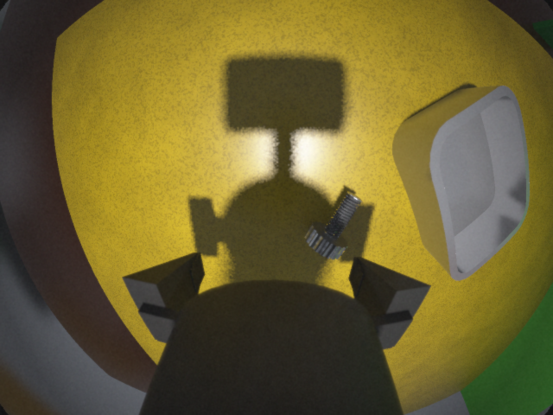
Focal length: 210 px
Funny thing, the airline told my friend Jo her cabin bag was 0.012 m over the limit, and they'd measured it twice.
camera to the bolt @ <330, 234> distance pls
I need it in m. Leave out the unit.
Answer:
0.132
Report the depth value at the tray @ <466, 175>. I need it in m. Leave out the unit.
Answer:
0.125
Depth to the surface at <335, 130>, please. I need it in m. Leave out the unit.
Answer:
0.126
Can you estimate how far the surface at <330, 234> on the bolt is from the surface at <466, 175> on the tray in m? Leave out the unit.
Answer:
0.132
